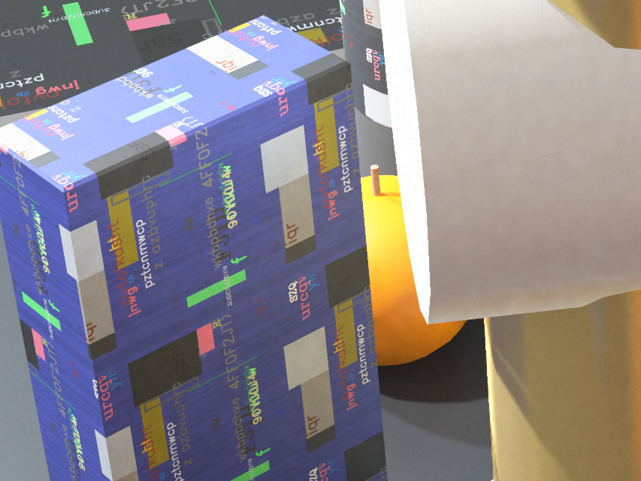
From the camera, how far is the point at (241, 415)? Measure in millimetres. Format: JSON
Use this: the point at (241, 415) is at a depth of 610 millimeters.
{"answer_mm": 610}
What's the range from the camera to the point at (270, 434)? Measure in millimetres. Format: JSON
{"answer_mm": 620}
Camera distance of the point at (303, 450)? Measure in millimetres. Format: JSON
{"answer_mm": 630}
